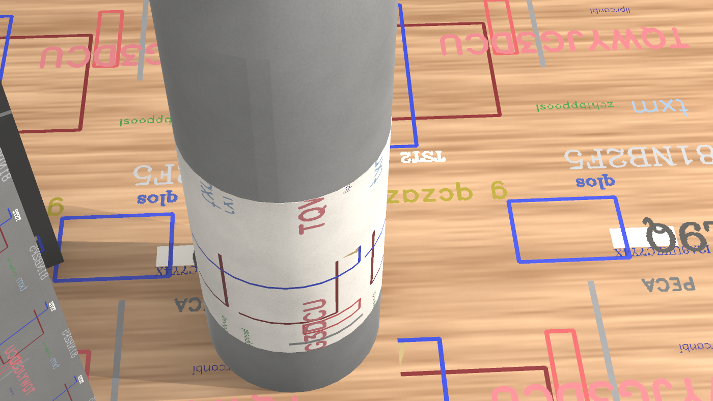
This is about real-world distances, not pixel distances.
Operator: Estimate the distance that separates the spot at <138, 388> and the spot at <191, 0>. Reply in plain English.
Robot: 24.9 cm
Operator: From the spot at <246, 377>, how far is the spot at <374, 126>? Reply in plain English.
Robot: 18.3 cm
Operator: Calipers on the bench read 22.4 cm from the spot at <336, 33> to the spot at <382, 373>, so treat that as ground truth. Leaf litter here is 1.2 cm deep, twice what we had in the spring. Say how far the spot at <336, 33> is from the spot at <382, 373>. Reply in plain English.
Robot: 22.4 cm
